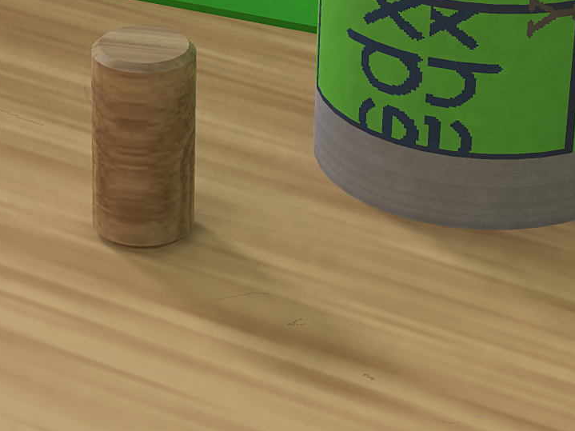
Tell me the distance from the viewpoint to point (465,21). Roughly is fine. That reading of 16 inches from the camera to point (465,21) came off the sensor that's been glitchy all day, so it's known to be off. About 19 inches
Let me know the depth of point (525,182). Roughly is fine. About 19 inches
